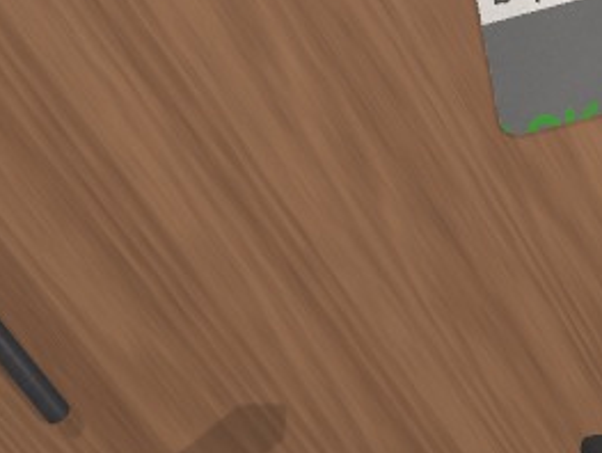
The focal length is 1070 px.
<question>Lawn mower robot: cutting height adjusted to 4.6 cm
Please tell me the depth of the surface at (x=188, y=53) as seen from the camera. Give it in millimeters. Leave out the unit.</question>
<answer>185</answer>
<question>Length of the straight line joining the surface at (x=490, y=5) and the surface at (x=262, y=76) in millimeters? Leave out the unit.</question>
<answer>40</answer>
